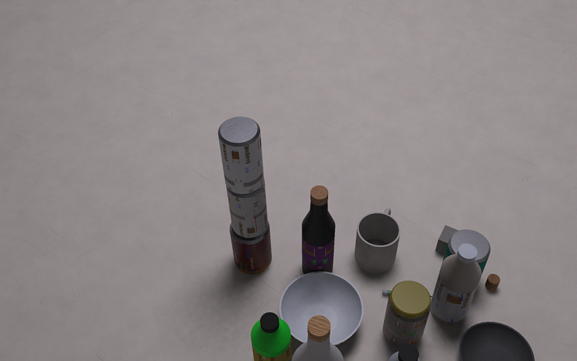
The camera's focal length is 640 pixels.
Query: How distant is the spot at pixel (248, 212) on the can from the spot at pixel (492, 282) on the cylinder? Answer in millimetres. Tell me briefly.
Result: About 474mm, straight-line.
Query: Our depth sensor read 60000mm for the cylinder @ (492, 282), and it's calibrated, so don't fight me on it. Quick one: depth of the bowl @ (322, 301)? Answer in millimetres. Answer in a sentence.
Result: It's about 1184mm away.
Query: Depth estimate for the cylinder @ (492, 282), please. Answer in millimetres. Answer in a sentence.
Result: It looks closer to 1179mm, so I'd double-check that 60000mm.
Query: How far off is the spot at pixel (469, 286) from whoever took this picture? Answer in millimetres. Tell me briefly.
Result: Looks like 1051mm.
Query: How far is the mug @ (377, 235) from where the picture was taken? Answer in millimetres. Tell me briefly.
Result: Somewhere near 1264mm.
